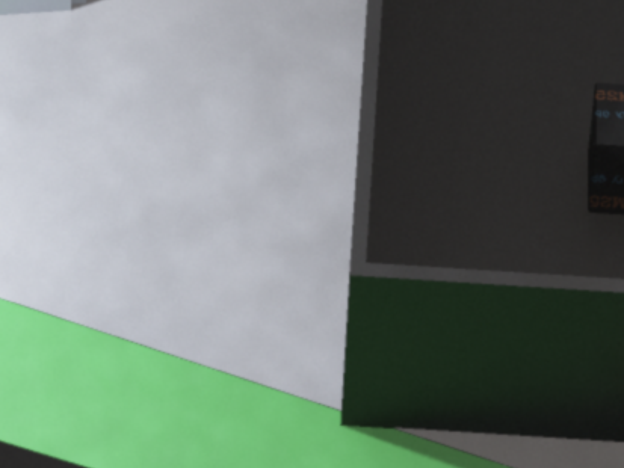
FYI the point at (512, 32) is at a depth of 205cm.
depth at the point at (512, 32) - 205cm
